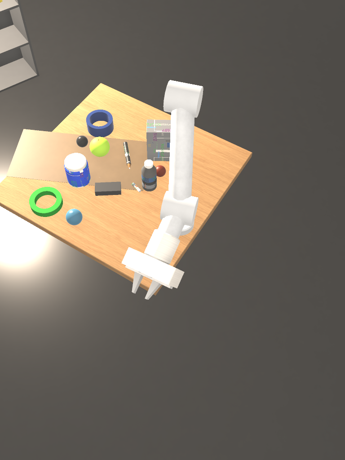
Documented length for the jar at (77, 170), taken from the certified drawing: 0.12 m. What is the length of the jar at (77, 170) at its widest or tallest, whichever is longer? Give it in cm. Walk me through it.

Real span ≈ 12.0 cm (your figure)
Answer: 12.0 cm
